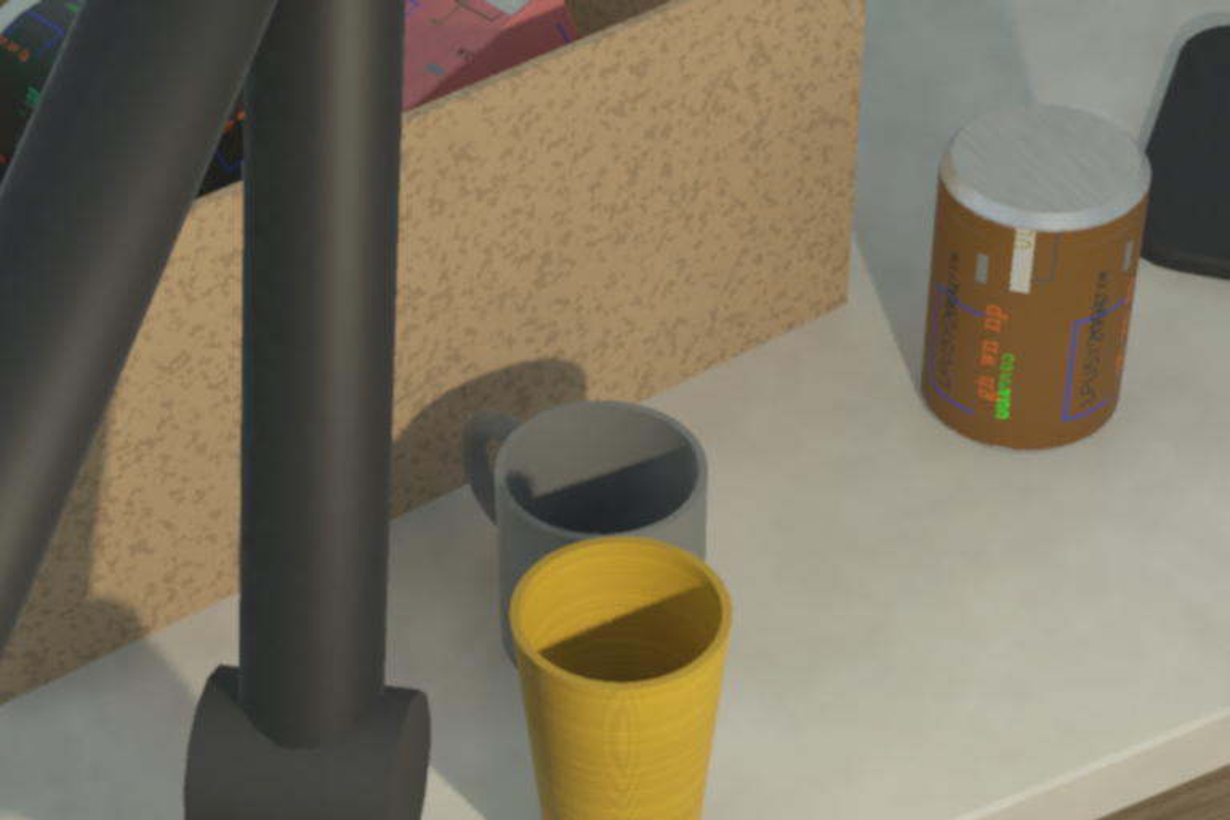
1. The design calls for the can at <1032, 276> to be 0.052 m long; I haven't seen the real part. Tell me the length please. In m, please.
0.126 m
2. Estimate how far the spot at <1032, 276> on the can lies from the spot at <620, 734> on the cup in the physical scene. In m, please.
0.273 m
